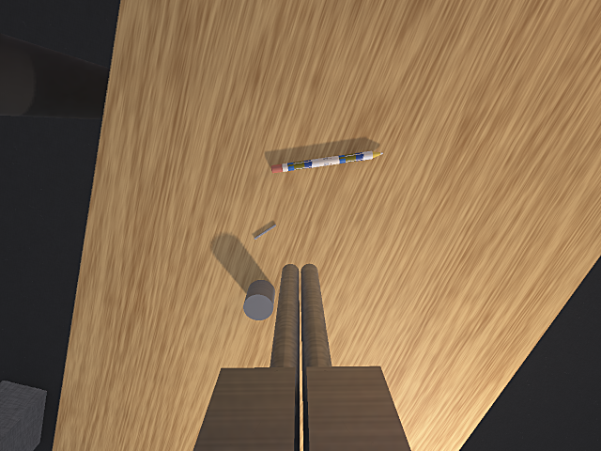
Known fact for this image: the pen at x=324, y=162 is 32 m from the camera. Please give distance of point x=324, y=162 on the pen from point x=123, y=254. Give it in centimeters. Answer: 26.2 cm
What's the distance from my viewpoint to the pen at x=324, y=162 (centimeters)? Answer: About 32.1 cm, going by the photo. Is 32 m a typo?
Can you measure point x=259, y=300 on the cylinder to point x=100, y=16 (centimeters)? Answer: 104.4 cm
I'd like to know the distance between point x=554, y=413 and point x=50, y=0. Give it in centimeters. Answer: 254.5 cm
